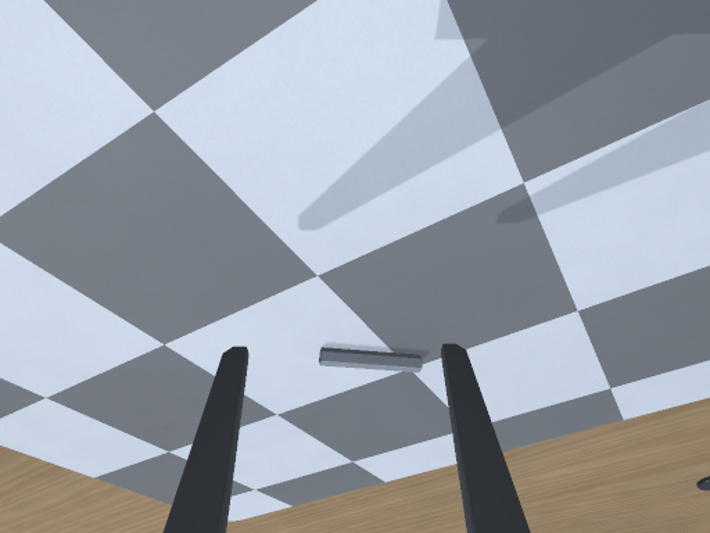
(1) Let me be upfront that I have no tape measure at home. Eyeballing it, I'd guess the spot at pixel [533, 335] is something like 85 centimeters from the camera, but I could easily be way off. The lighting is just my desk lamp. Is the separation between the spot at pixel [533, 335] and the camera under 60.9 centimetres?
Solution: Yes
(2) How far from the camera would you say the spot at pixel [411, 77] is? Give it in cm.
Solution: 9.3 centimetres
